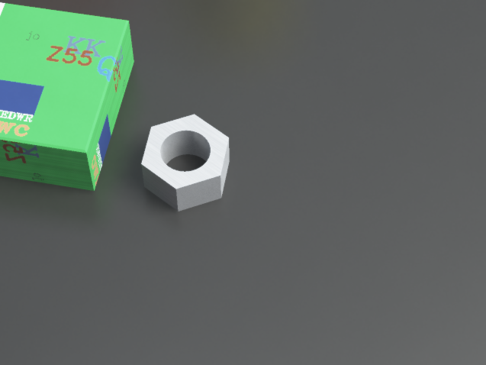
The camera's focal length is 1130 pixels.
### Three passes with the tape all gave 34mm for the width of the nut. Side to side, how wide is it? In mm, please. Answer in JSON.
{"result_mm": 34}

